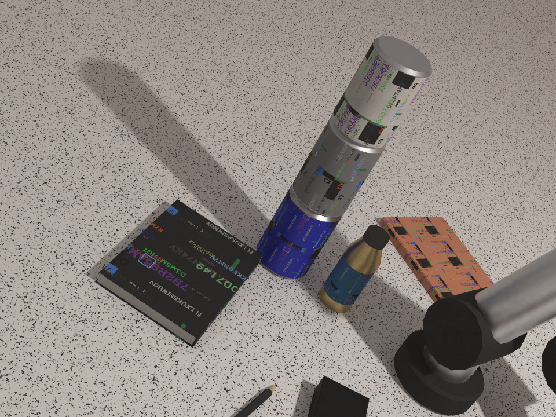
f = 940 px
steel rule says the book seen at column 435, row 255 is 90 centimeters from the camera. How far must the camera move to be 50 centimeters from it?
40 centimeters
